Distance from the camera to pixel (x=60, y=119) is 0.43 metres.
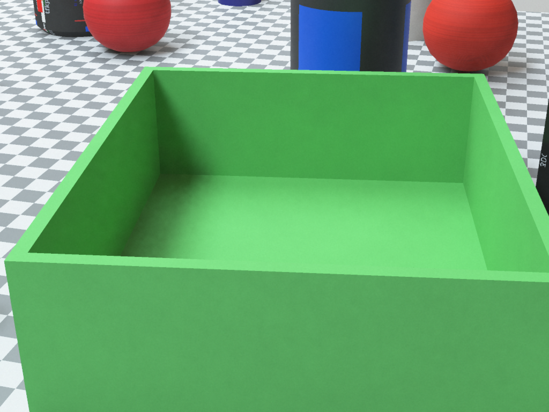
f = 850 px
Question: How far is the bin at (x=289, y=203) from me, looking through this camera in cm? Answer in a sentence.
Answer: Relative to the camera, the bin at (x=289, y=203) sits at a depth of 33.8 cm.

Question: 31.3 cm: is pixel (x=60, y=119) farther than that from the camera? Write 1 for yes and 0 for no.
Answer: 1

